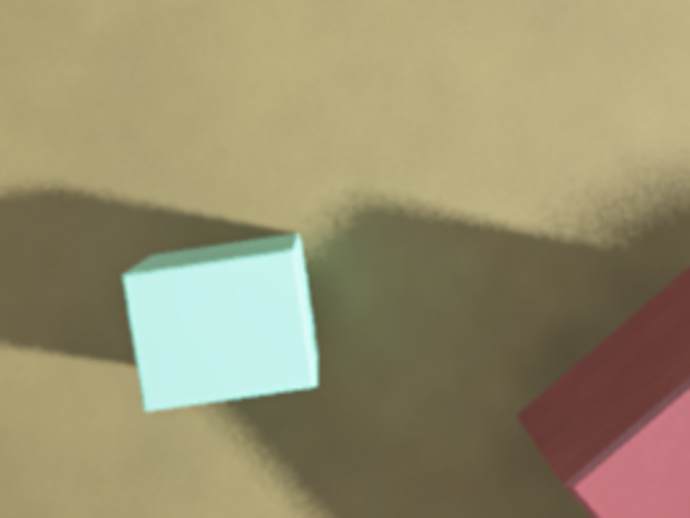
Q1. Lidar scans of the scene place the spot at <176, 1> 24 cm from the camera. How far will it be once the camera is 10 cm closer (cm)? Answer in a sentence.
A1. That comes to 14 cm.

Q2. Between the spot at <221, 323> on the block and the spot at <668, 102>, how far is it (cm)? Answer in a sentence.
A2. The spot at <221, 323> on the block and the spot at <668, 102> are 11.1 cm apart.

